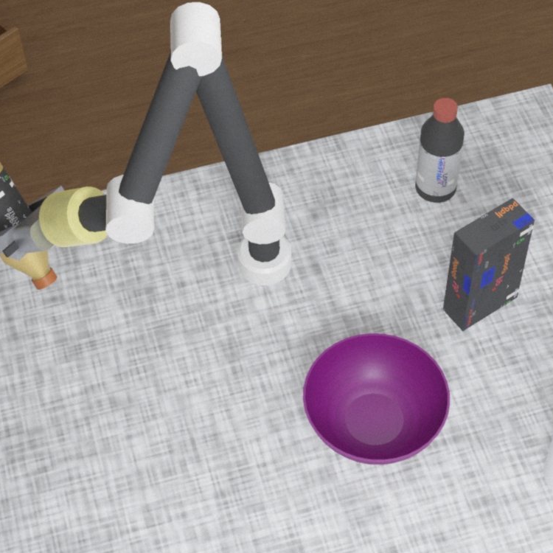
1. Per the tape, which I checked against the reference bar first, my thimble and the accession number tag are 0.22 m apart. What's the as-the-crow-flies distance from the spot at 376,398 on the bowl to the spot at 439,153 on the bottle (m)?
0.33 m
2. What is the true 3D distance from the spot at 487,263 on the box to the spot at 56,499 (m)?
0.58 m
